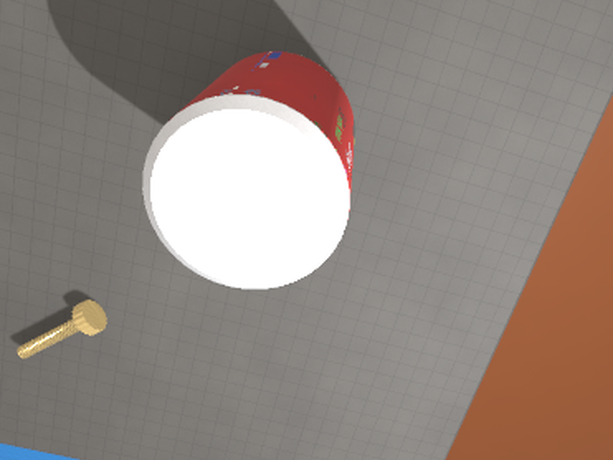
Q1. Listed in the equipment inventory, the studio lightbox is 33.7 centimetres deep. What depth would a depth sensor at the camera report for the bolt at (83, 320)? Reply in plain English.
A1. Close to 36.9 centimetres.

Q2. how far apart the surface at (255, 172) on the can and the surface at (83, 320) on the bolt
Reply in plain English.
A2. roughly 18.8 centimetres

